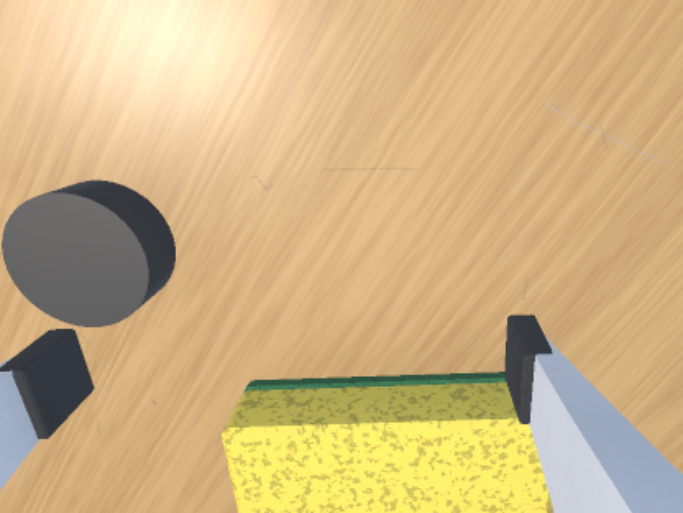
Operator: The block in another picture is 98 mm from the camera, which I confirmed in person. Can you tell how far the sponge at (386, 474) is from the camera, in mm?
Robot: 168
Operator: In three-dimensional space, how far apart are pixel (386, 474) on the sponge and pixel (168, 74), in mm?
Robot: 147
